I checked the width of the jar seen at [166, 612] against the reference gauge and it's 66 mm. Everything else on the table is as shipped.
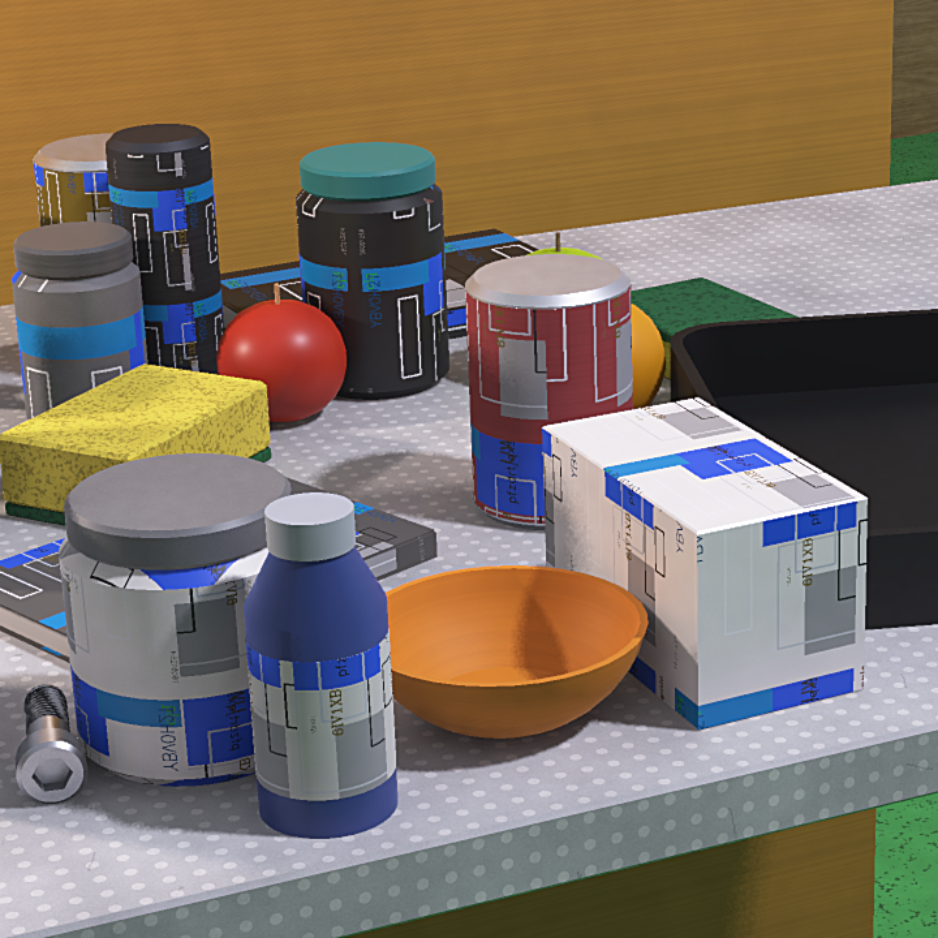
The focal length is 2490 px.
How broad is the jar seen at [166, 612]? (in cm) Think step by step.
Actual span ≈ 6.6 cm (as stated)
Answer: 6.6 cm
